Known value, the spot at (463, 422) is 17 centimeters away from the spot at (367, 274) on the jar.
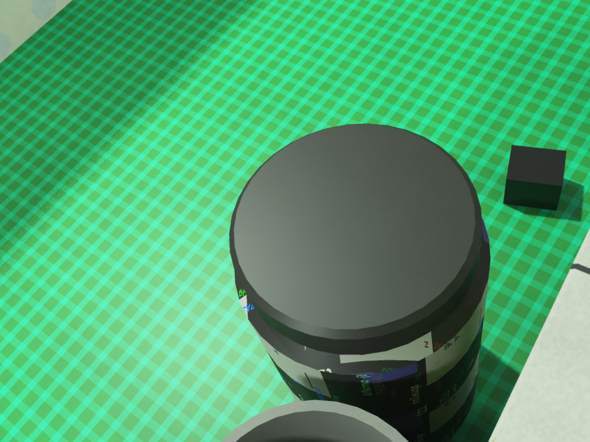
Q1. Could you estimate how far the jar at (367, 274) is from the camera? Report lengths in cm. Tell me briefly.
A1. 23.1 centimeters.

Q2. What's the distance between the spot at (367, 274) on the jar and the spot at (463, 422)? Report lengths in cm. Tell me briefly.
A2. Based on your figure, 17 centimeters.

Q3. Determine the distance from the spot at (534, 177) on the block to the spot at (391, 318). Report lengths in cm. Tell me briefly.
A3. Straight line: 22 centimeters.

